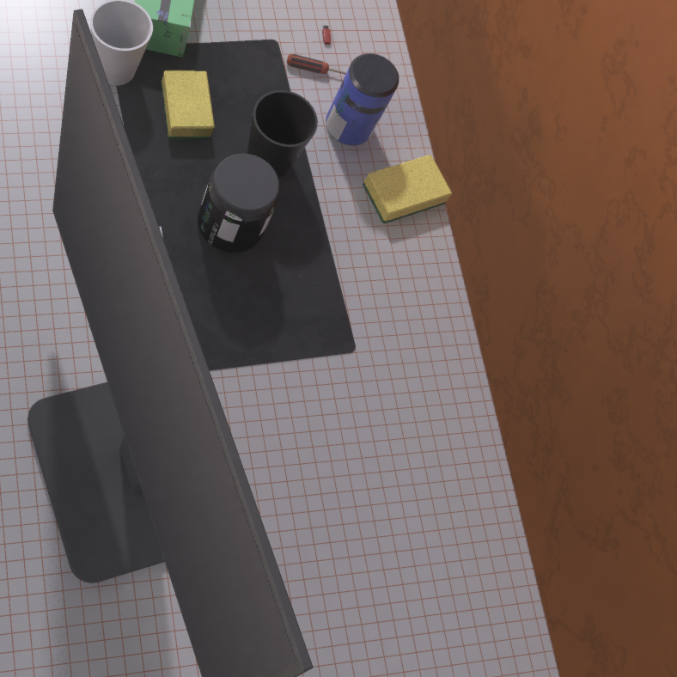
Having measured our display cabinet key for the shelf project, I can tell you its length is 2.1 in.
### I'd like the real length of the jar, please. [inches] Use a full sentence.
The overall length of the jar works out to 4.9 in.

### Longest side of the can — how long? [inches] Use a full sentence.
The span of the can along its longest direction is 5 in.

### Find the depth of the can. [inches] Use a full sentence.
The distance between the lens and the can is 59 in.

